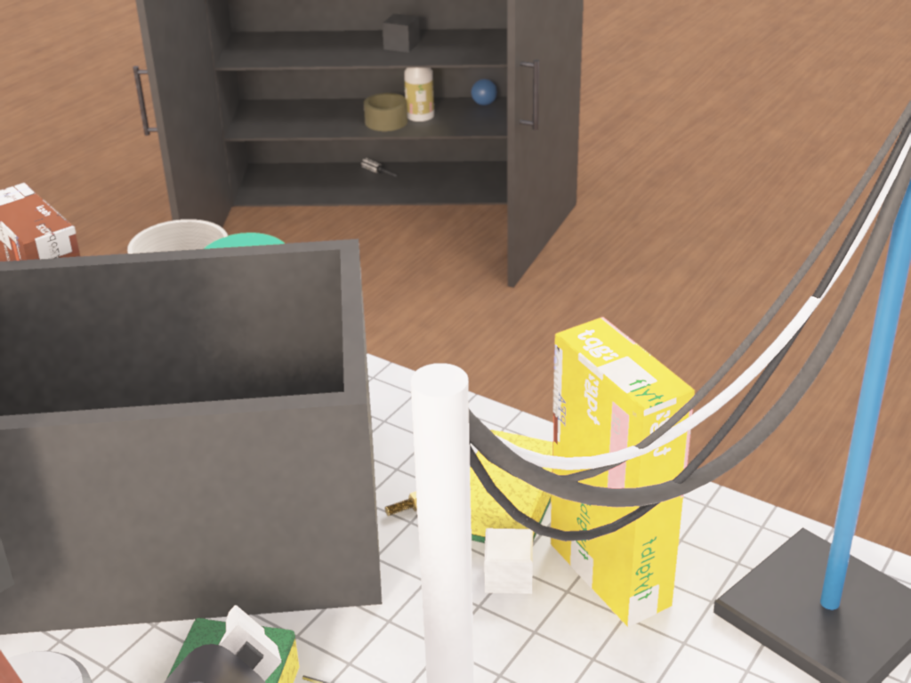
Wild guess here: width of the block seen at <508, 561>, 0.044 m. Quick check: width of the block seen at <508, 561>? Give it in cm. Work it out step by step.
Depth: about 85.5 cm
Opposite edges: (485, 561), (531, 561)
Span in pixels = 531 - 485 = 46 px
Focal length: about 1290 px
Real span = depth * span in pixels / focal length = 85.5 * 46 / 1290 = 3.0 cm
